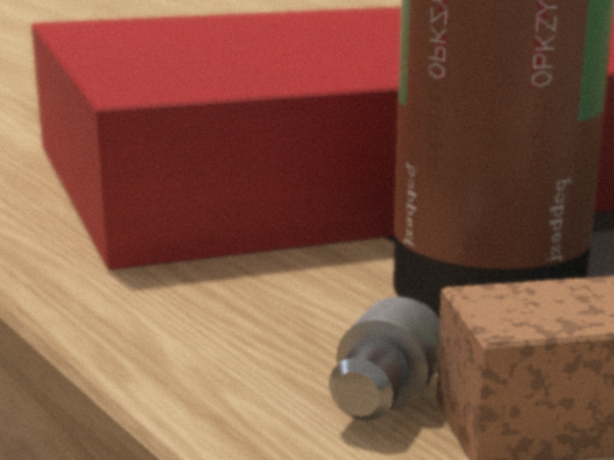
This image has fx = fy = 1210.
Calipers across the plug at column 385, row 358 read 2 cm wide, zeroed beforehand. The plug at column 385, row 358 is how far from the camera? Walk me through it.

True size = 2.0 cm (from the question)
Endpoints: (352, 325), (420, 394)
Size in the image = √((420 - 352)² + (394 - 325)²) = 97 px
Distance from the camera = focal length · true size / size in the image = 1210 · 2.0 / 97 = 24.9 cm
